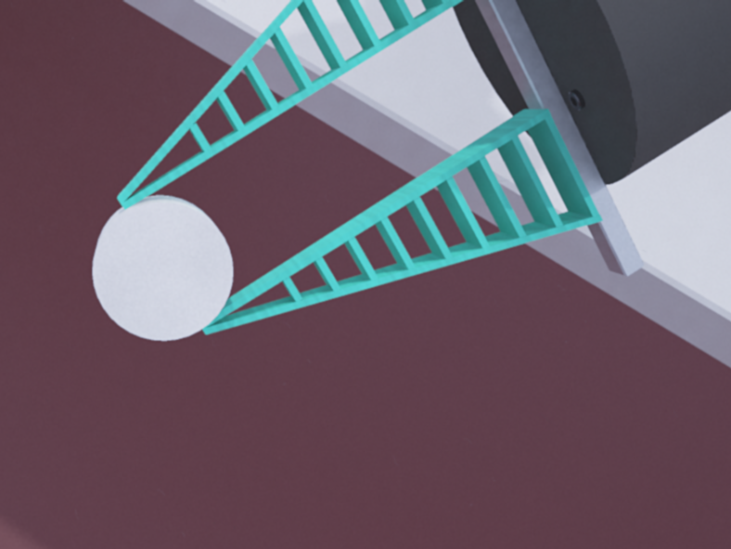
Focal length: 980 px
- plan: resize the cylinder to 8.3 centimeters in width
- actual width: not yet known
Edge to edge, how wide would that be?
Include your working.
Depth ≈ 22.8 cm
Opposite edges: (110, 218), (212, 320)
Apparent size = √((212 - 110)² + (320 - 218)²) = 144 px
True size = depth × apparent size / focal length = 22.8 × 144 / 980 = 3.4 cm
